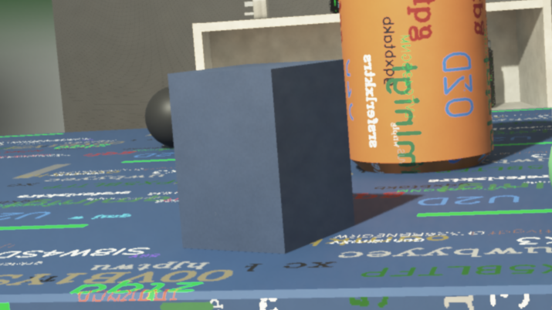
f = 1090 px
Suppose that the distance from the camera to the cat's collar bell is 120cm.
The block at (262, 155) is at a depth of 35.6cm.
